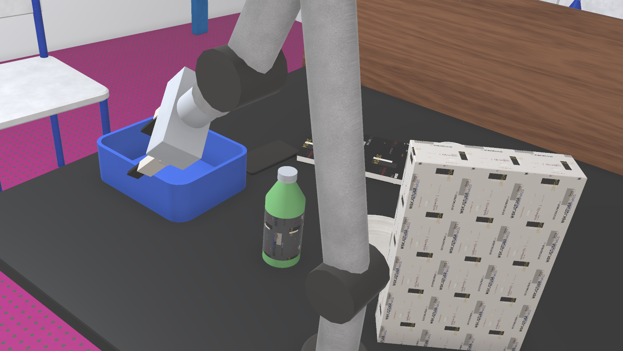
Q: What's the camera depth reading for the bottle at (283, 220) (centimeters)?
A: 89.2 cm
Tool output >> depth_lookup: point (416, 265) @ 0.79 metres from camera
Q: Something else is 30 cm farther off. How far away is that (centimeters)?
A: 109 cm
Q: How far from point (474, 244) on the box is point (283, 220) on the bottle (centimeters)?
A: 31.4 cm
